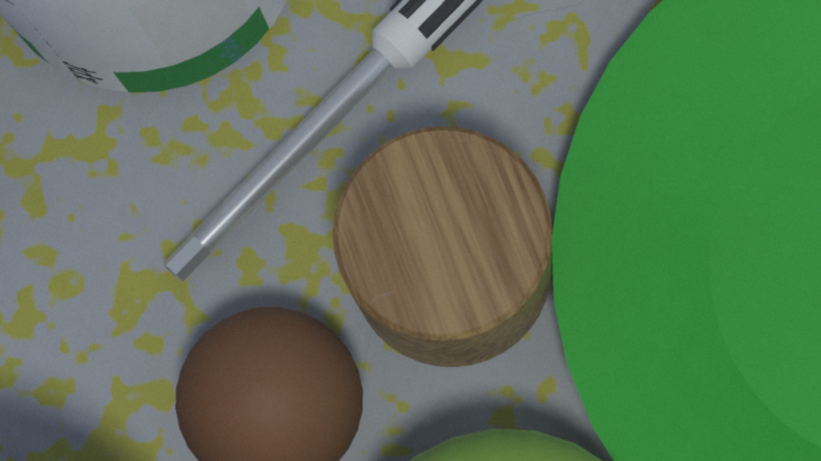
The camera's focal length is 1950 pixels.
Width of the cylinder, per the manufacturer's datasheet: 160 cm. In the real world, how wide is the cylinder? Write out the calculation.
160 cm can't be right, so I'll go by the picture.
Distance ~ 43.0 cm
Opposite edges: (350, 294), (544, 197)
Size in the image = sqrt((544 - 350)**2 + (294 - 197)**2) = 217 px
True size = distance * size in the image / focal length = 43.0 * 217 / 1950 = 4.8 cm
